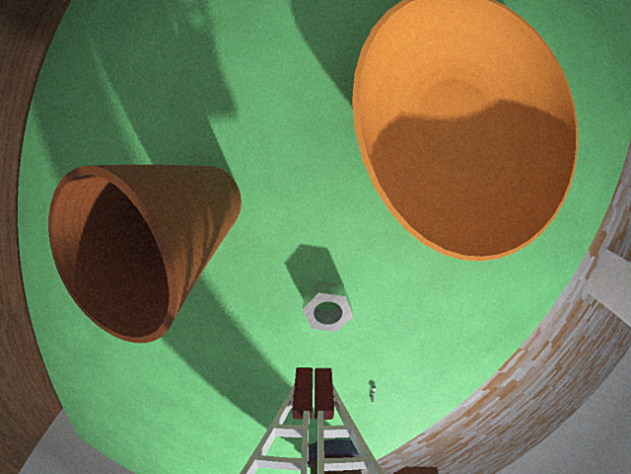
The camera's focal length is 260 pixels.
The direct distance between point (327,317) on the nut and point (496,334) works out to 7.1 inches.
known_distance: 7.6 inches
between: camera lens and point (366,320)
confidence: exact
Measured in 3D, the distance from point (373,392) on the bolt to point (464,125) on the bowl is 9.4 inches.
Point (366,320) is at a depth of 7.6 inches.
